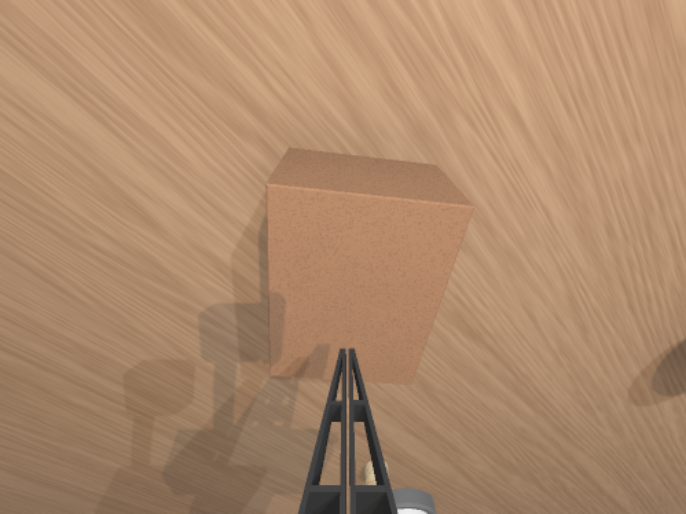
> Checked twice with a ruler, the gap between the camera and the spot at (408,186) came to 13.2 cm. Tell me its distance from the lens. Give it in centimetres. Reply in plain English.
The camera is 13.2 cm from the spot at (408,186).
